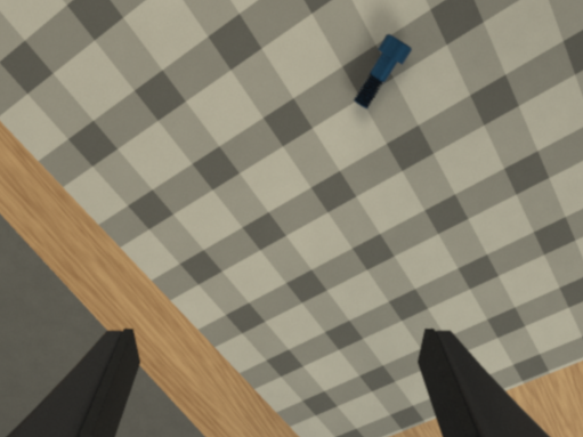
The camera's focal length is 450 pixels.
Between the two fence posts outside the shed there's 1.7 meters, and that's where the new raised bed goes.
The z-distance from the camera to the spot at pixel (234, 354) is 0.27 meters.
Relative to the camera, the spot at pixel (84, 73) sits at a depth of 0.2 meters.
